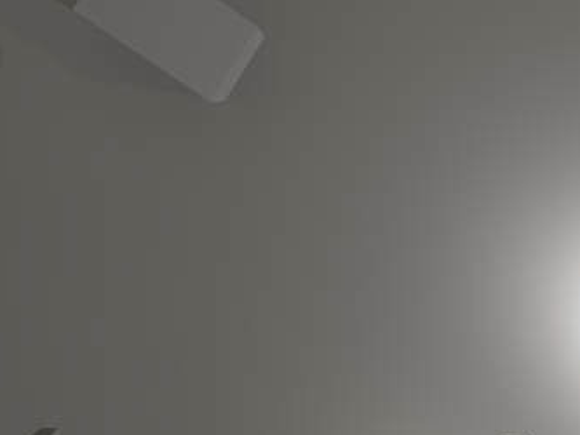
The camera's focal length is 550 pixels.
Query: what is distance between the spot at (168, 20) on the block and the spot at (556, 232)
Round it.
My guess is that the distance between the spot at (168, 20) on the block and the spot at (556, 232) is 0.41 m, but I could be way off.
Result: about 0.15 m
